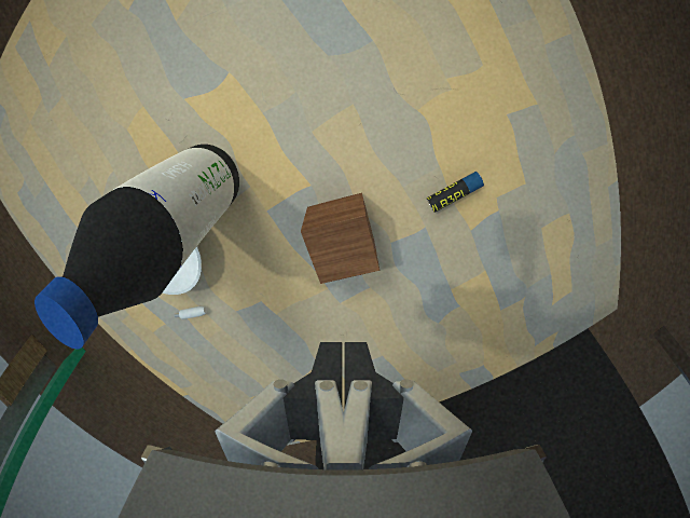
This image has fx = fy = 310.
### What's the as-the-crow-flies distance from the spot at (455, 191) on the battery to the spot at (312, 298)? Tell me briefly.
Looks like 0.173m.

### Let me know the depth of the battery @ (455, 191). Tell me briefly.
Depth: 0.237m.

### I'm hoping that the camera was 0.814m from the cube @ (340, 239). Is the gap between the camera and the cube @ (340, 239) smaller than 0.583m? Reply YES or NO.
YES

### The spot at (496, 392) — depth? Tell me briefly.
0.542m from the camera.

